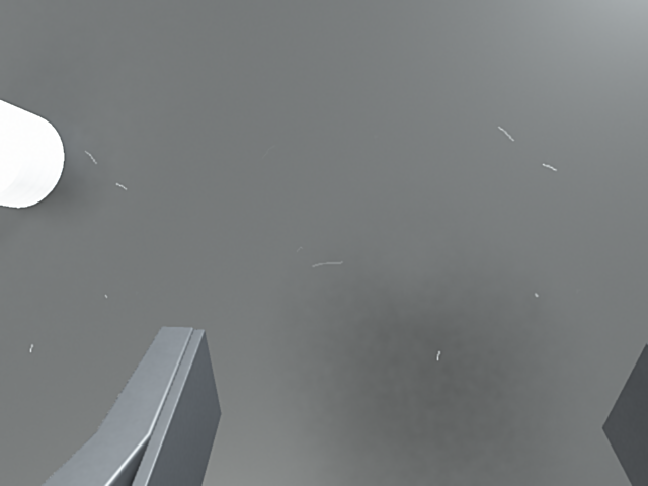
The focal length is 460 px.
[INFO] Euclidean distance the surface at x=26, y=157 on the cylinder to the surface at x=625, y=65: 229 millimeters
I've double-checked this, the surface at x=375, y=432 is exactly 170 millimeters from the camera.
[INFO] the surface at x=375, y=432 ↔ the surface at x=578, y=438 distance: 69 millimeters
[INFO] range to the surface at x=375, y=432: 170 millimeters
